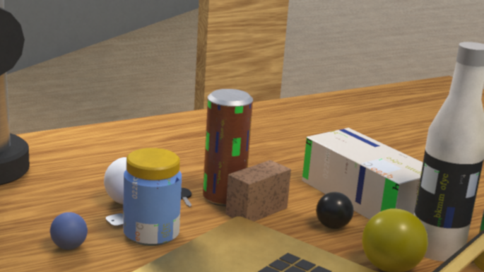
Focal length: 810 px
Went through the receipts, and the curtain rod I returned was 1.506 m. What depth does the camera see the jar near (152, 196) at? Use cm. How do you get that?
True size ≈ 10.6 cm
Endpoints: (151, 245), (153, 148)
Size in pixels = √((153 − 151)² + (245 − 148)²) = 97 px
Distance from the camera = focal length × true size ÷ size in pixels = 810 × 10.6 ÷ 97 = 88.5 cm
